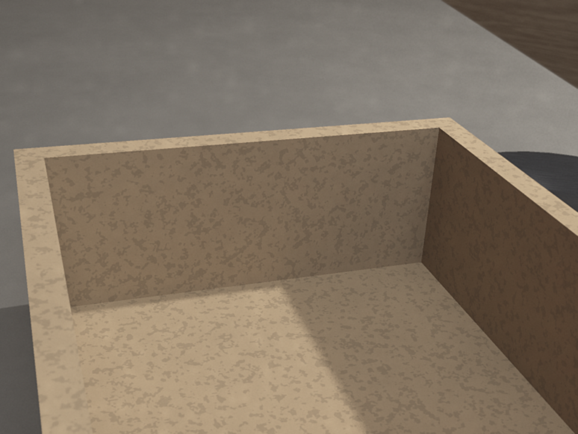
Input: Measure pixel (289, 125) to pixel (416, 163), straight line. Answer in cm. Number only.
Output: 21
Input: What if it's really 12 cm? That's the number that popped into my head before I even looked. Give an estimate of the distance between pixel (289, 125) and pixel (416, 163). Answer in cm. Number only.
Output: 21
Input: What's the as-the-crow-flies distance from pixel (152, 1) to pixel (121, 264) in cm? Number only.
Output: 59
